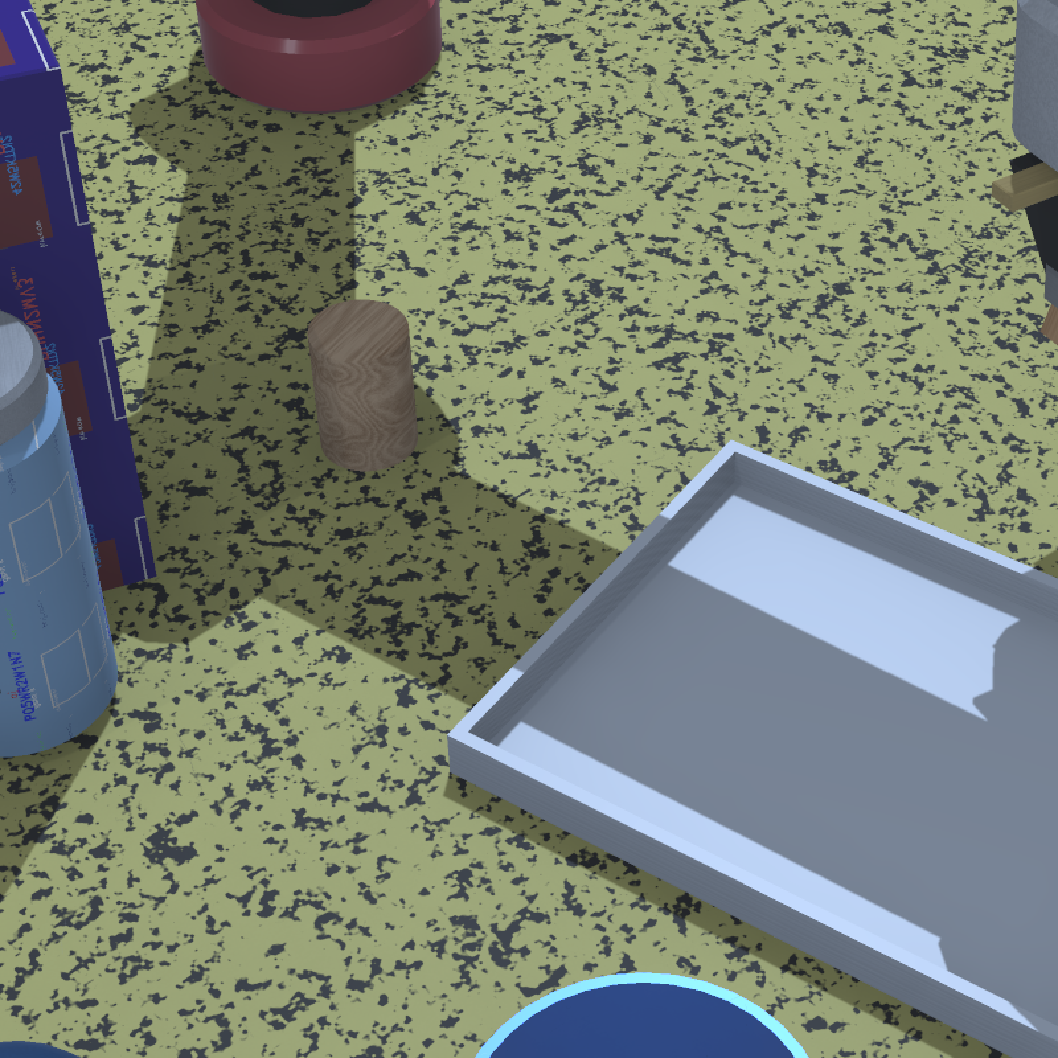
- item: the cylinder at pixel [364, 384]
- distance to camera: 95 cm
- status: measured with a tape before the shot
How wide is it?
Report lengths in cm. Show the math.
Depth ≈ 95.0 cm (given)
Endpoints: (315, 389), (412, 381)
Span in pixels = sqrt((412 - 315)^2 + (389 - 381)^2) = 97 px
Focal length ≈ 2460 px
Actual span = depth * span in pixels / focal length = 95.0 * 97 / 2460 = 3.7 cm
